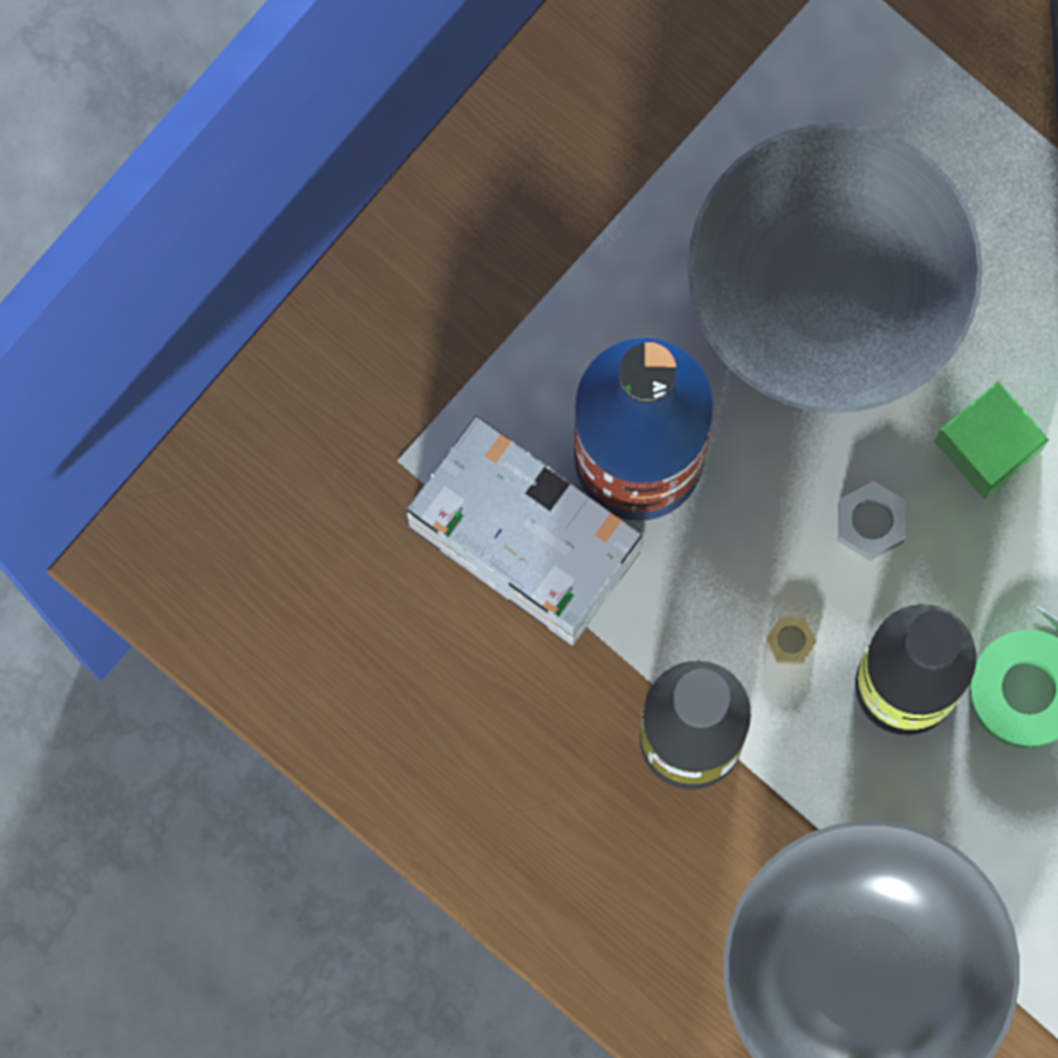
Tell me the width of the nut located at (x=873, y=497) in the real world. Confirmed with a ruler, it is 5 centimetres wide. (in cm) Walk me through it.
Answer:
Real span = 5.0 cm (from the question)
Answer: 5.0 cm
